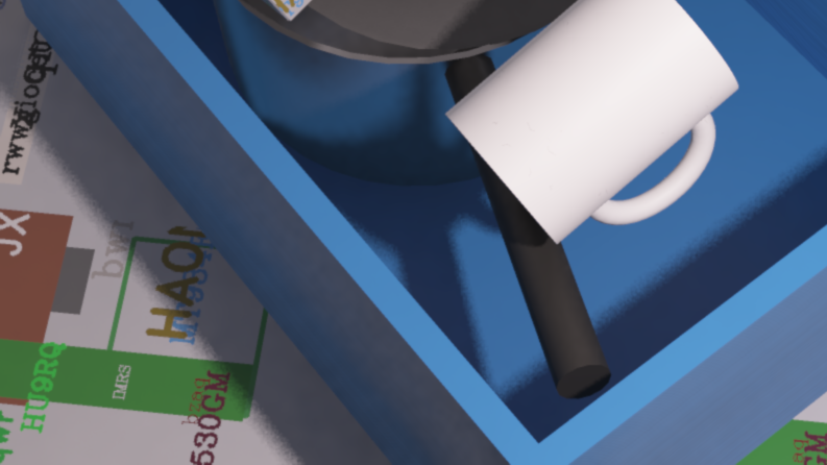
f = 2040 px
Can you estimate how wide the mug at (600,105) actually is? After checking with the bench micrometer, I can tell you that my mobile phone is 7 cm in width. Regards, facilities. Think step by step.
Depth ≈ 75.8 cm
Endpoints: (515, 195), (703, 34)
Size in pixels = √((703 - 515)² + (195 - 34)²) = 248 px
True size = depth × size in pixels / focal length = 75.8 × 248 / 2040 = 9.2 cm
